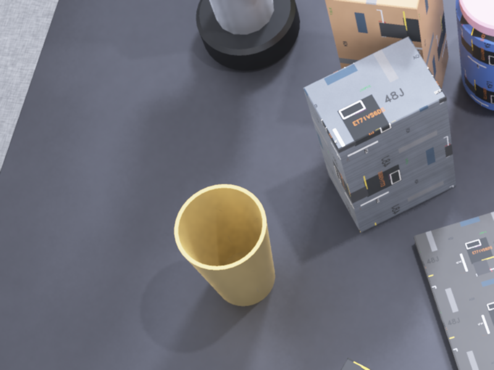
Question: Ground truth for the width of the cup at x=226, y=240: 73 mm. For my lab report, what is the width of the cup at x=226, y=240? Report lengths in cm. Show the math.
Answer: Real span = 7.3 cm (as stated)
So the width is 7.3 cm.
